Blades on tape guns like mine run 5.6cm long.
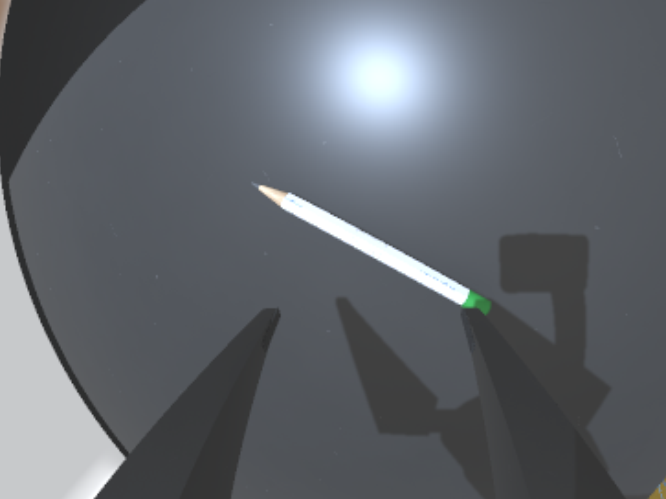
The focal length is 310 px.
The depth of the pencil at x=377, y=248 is 13.8cm.
